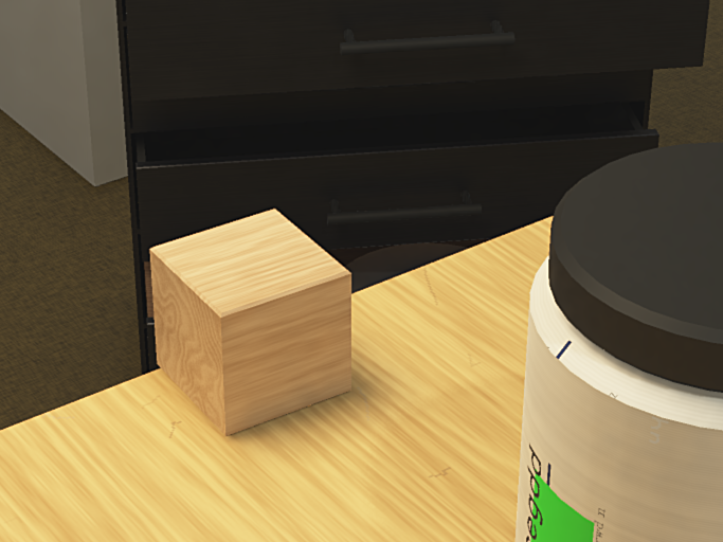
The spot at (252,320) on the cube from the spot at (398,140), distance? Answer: The Euclidean distance from the spot at (252,320) on the cube to the spot at (398,140) measures 1591 mm.
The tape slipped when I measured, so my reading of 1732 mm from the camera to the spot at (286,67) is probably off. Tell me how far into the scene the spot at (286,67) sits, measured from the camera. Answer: The scene depth at the spot at (286,67) is 1675 mm.
